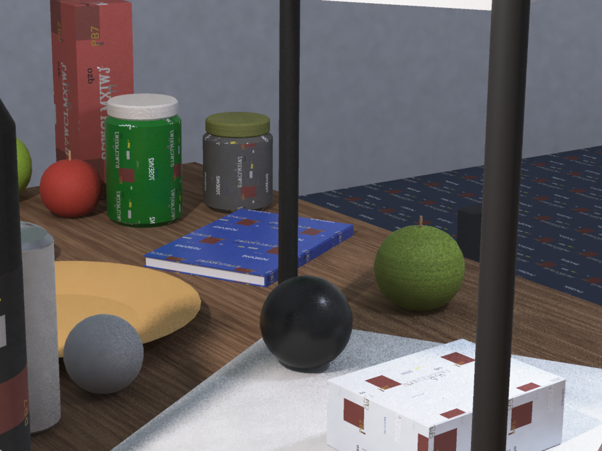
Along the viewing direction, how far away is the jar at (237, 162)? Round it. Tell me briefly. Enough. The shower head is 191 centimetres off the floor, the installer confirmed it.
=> The jar at (237, 162) sits about 144 centimetres away.
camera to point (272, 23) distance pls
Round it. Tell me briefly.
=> Around 459 centimetres.
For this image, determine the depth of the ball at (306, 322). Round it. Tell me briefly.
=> It's roughly 97 centimetres from the lens.
